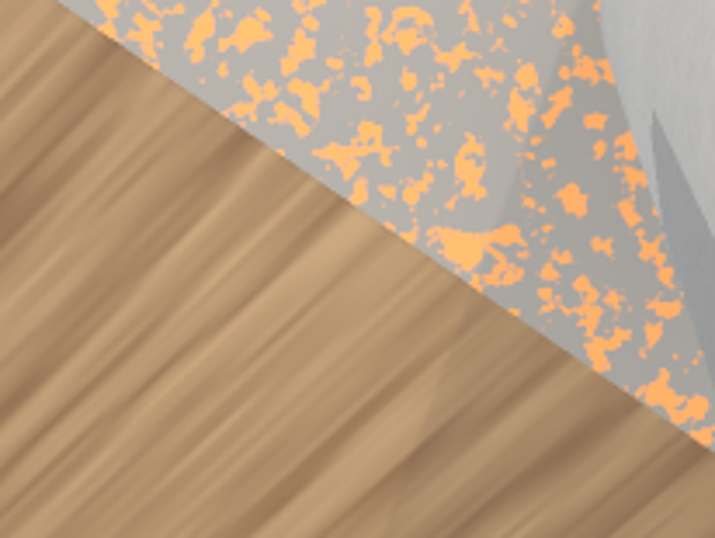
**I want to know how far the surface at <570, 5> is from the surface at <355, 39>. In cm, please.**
2.6 cm

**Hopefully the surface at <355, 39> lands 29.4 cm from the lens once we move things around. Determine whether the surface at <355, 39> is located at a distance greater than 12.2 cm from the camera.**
yes

